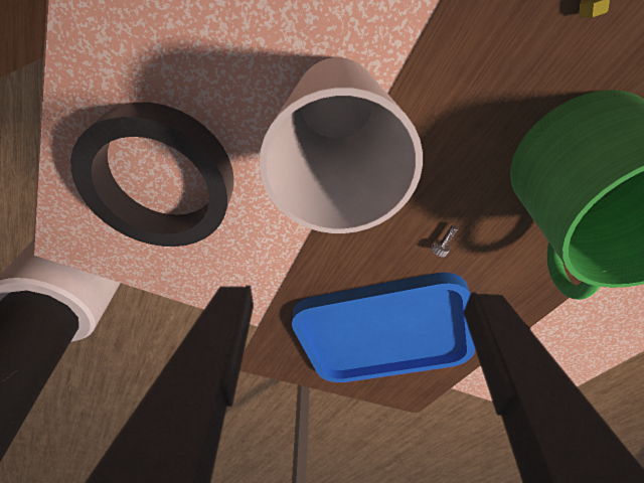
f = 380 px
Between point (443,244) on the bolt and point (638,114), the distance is 141 millimetres.
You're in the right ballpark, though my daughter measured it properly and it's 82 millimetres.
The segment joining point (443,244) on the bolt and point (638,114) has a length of 82 millimetres.
